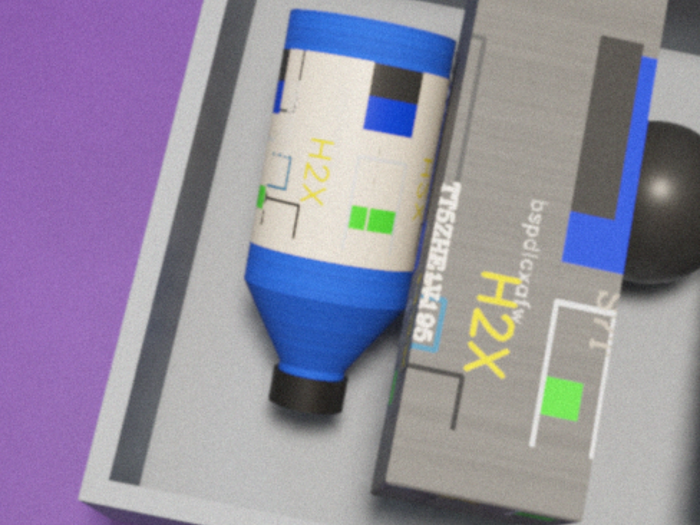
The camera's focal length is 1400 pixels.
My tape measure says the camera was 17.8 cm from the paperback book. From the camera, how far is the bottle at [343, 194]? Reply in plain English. That's 51.2 cm.
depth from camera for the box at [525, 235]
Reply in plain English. It's 47.5 cm away.
